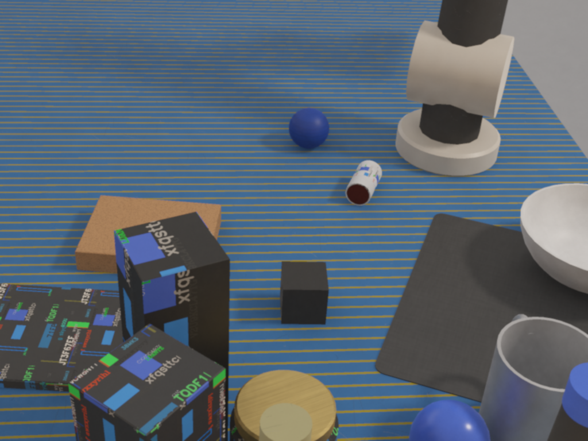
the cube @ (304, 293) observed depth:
876 mm
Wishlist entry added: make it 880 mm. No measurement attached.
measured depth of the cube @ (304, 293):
876 mm
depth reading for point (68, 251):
982 mm
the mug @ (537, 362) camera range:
790 mm
